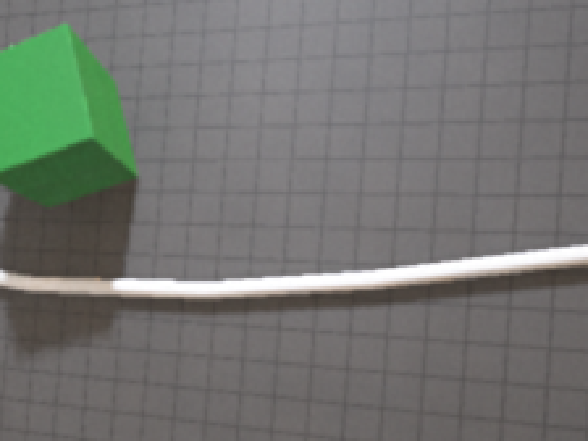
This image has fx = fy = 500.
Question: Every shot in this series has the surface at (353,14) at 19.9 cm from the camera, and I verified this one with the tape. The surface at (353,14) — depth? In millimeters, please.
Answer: 199 millimeters.

